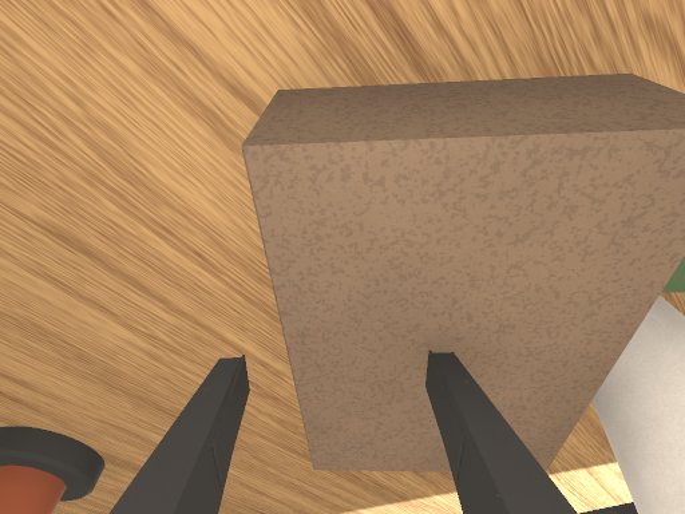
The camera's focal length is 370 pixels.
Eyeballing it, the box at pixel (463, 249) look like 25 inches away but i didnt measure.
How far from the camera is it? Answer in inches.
4 inches

